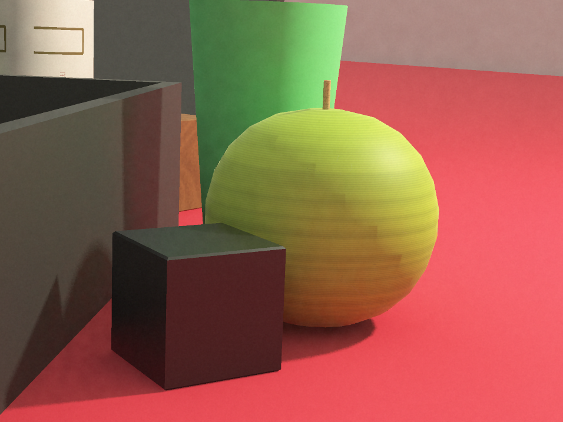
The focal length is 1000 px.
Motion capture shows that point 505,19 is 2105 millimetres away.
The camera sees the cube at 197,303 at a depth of 214 millimetres.
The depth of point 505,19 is 2105 millimetres.
